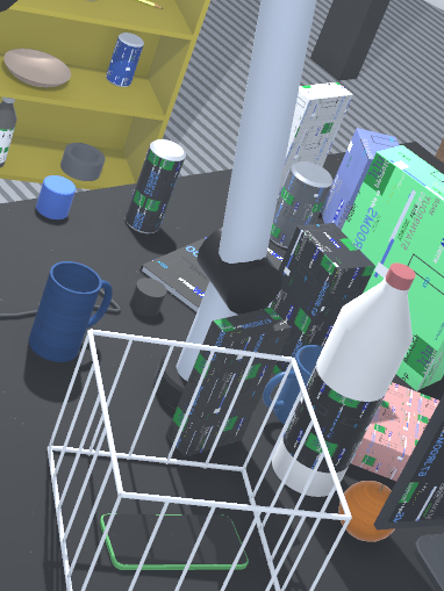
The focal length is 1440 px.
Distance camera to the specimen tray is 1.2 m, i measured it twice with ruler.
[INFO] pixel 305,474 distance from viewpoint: 1.72 m
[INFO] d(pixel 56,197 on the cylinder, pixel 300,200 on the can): 0.37 m
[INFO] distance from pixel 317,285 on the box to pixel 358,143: 0.45 m
